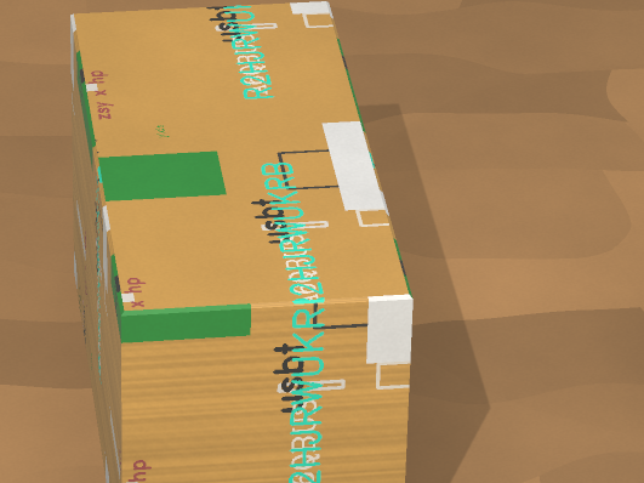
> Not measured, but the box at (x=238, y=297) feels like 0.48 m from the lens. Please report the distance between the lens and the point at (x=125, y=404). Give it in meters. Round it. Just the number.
0.84
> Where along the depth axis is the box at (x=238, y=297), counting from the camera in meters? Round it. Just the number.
0.83
